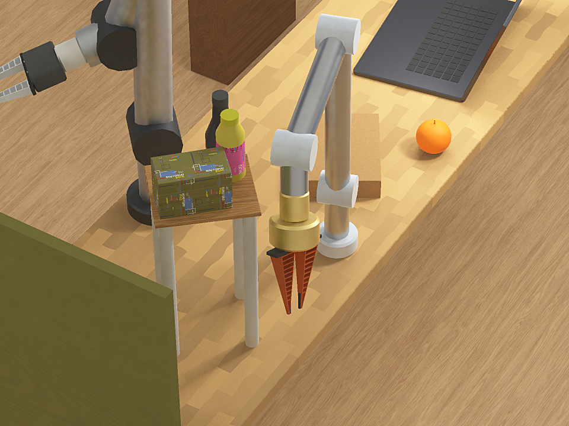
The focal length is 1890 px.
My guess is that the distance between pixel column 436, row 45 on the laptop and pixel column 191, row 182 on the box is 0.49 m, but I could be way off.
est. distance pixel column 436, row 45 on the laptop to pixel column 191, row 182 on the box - 1.03 m
